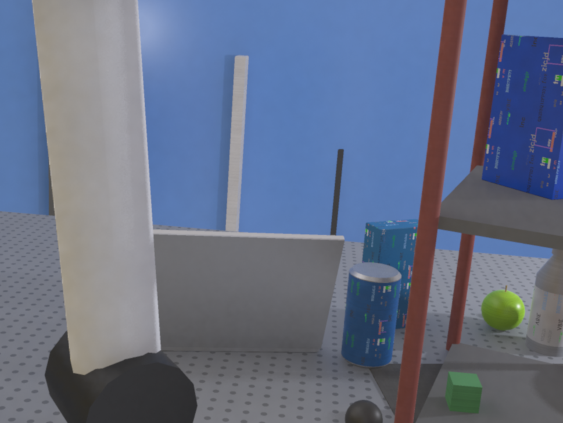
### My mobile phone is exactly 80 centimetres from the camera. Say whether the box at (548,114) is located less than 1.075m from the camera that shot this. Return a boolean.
true

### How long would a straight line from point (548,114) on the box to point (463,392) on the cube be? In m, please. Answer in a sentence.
The direct distance between point (548,114) on the box and point (463,392) on the cube works out to 0.312m.

